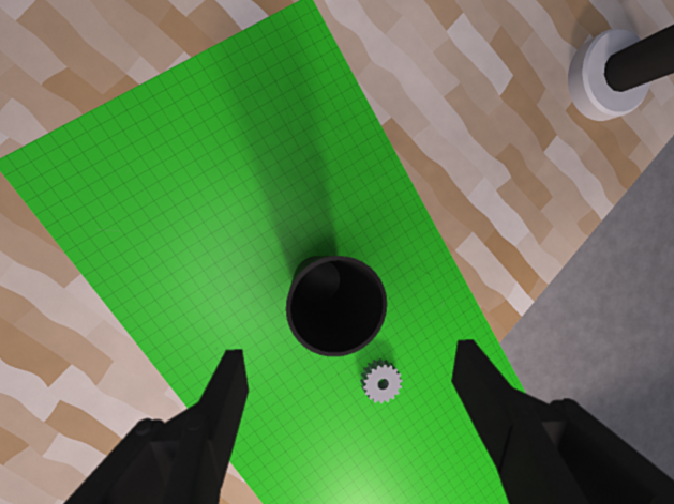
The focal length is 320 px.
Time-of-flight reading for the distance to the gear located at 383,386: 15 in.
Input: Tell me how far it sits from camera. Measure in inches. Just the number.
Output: 15
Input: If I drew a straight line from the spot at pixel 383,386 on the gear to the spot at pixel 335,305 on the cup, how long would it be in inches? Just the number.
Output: 4.9
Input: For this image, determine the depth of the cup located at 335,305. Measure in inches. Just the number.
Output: 13.4
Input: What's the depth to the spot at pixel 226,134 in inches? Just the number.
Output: 13.1
